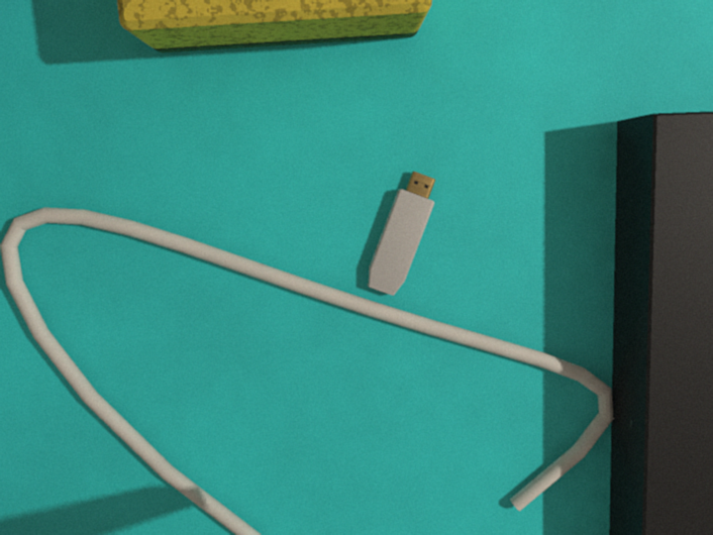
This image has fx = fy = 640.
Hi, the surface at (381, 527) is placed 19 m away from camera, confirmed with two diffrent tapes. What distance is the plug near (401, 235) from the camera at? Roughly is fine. 0.21 m
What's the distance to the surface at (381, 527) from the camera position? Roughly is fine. It looks closer to 0.23 m, so I'd double-check that 19 m.
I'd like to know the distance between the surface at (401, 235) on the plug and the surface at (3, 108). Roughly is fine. 0.14 m
